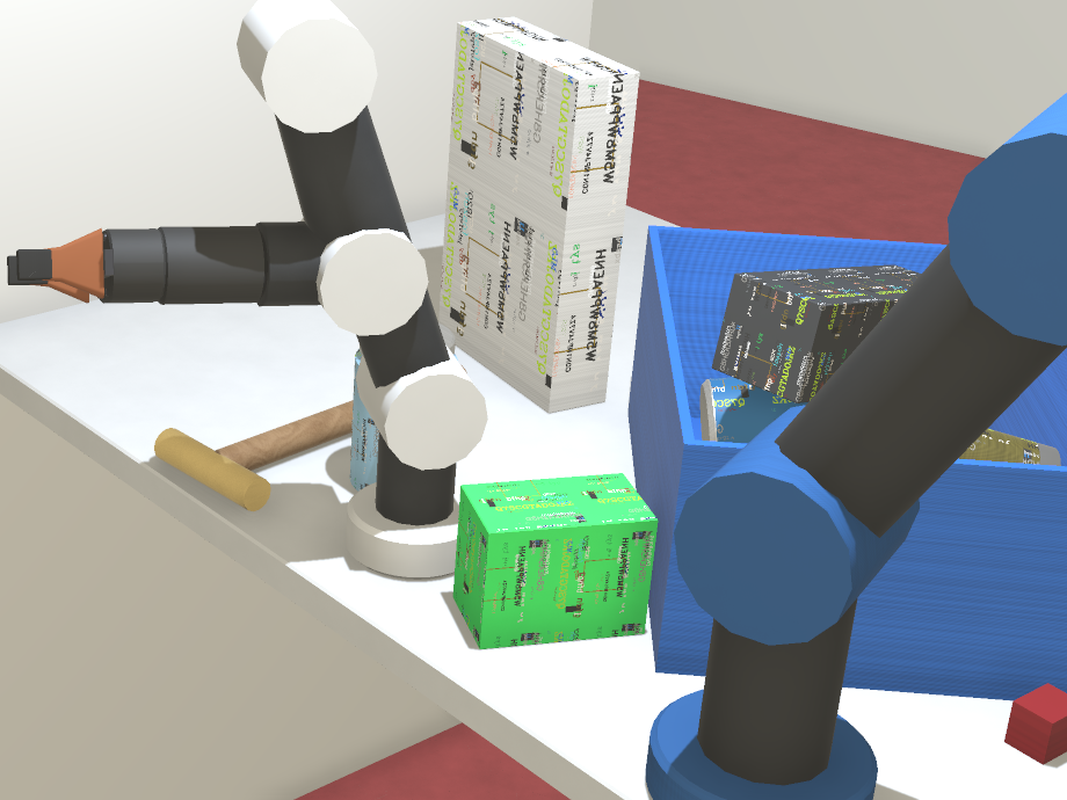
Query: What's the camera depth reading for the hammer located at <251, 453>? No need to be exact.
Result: around 59 in
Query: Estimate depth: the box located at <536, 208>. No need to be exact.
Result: around 62 in
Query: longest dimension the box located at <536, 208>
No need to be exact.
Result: around 12 in
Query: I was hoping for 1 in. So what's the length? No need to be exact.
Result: around 12 in
